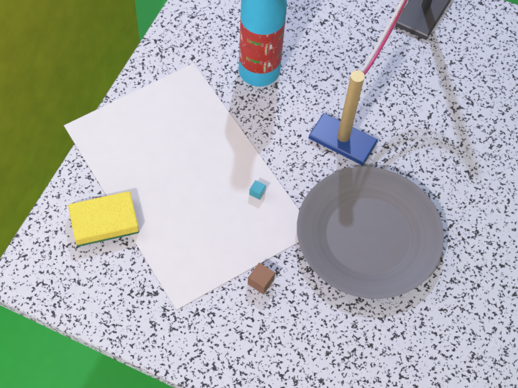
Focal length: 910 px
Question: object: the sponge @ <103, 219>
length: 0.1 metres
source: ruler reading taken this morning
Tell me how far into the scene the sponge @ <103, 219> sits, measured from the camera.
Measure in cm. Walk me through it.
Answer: Real size = 10.0 cm (your figure)
Opposite edges: (72, 225), (134, 211)
Size in the image = sqrt((134 - 72)^2 + (225 - 211)^2) = 64 px
Distance = focal length * real size / size in the image = 910 * 10.0 / 64 = 142.2 cm
